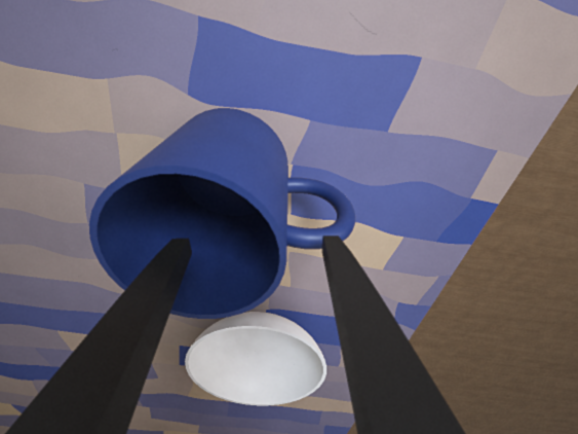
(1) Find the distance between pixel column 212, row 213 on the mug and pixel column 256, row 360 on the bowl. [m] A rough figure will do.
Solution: about 0.19 m
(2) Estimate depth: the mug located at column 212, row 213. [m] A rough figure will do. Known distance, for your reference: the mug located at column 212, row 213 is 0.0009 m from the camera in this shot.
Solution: Roughly 0.21 m. The 0.0009 m figure must have the wrong number or unit.
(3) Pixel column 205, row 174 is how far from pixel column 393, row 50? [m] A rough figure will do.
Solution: about 0.13 m
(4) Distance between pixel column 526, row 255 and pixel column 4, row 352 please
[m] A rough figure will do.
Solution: about 1.81 m
